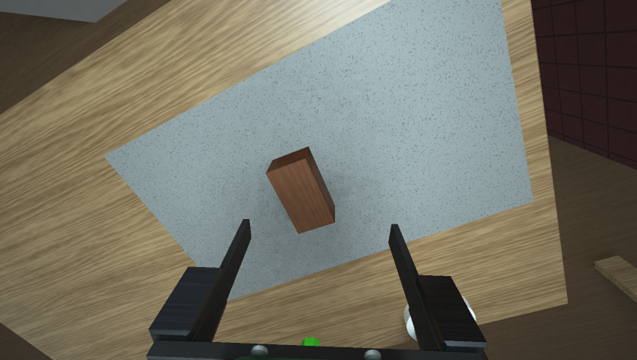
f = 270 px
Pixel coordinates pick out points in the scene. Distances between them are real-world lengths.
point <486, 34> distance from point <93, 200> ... 44.7 cm
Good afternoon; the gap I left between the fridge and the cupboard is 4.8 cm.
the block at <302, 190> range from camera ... 26.1 cm
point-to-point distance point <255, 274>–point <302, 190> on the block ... 16.9 cm
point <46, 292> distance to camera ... 39.5 cm
